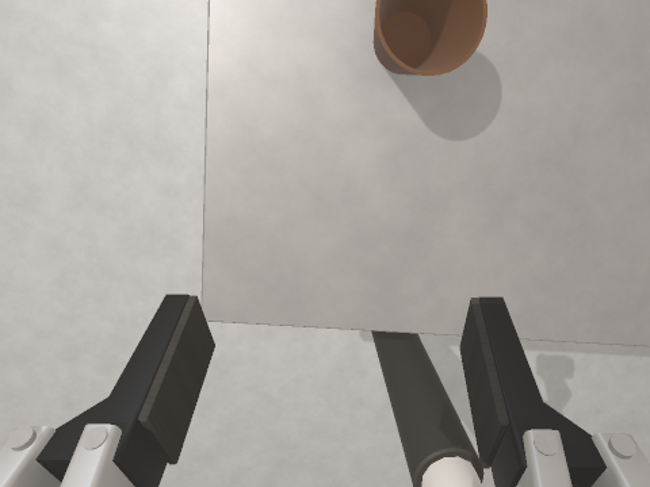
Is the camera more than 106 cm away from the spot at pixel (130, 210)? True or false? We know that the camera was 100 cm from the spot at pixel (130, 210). false
